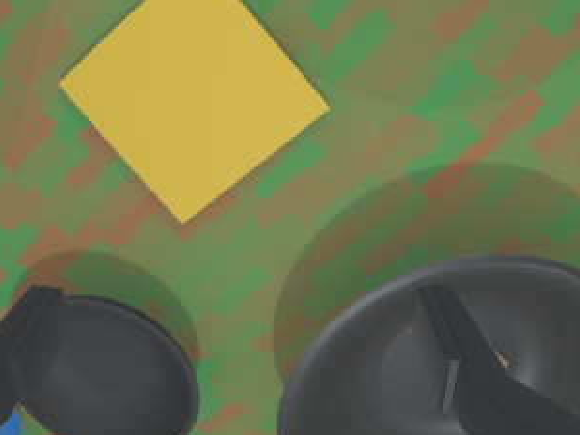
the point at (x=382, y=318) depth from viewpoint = 24.8 centimetres
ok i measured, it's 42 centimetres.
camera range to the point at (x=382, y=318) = 42 centimetres
